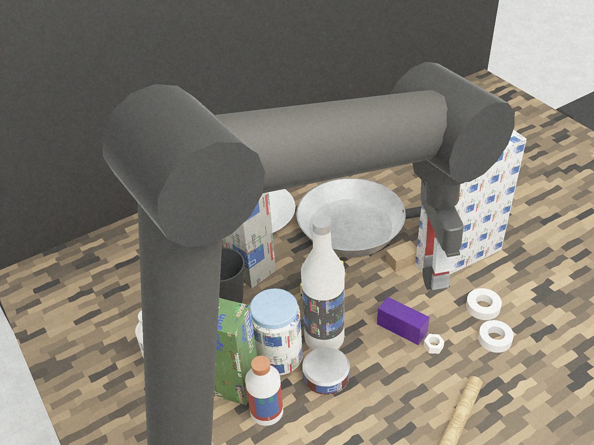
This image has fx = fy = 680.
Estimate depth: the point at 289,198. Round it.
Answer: The point at 289,198 sits about 158 cm away.
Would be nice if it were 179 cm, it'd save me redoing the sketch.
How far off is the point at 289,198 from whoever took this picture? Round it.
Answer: The point at 289,198 sits about 158 cm away.
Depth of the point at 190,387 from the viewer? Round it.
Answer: 75 cm, roughly.
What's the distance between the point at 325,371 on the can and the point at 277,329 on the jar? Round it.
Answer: Approximately 13 cm.
